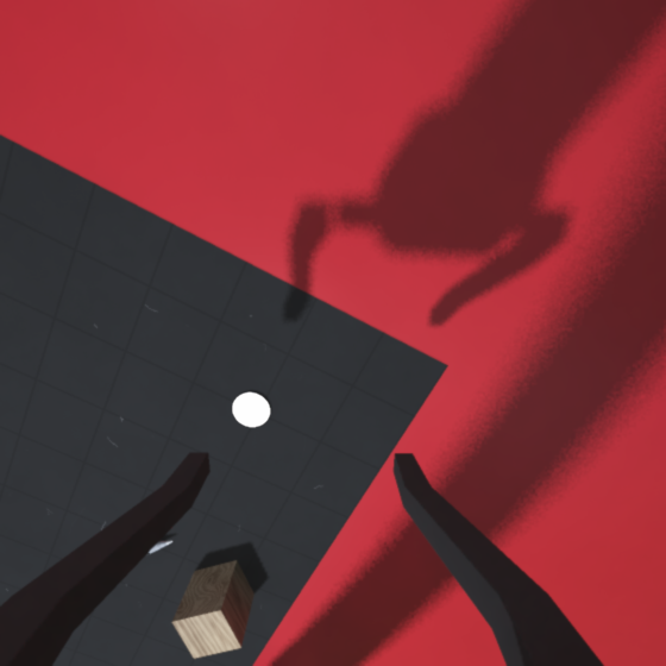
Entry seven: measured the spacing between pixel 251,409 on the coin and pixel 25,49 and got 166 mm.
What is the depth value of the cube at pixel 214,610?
Roughly 159 mm.

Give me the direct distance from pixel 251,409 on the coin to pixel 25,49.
166 mm.

